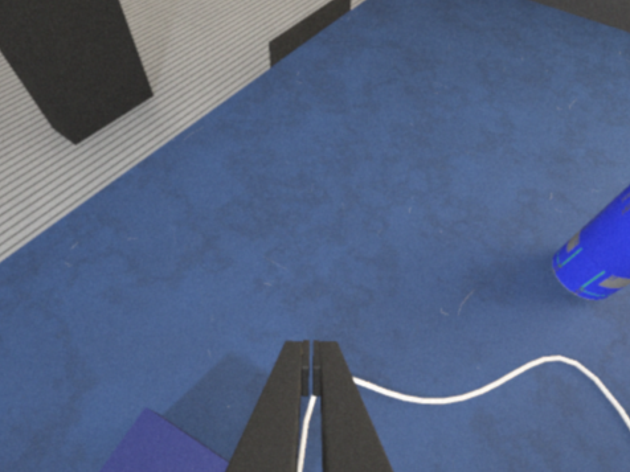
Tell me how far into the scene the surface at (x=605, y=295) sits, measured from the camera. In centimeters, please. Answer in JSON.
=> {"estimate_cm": 33.2}
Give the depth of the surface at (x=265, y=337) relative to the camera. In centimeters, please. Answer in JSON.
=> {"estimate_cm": 31.7}
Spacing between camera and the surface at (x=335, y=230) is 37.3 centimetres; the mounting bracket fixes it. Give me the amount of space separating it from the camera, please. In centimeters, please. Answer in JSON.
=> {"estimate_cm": 37.3}
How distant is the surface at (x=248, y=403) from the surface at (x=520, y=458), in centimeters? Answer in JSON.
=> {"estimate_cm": 19.3}
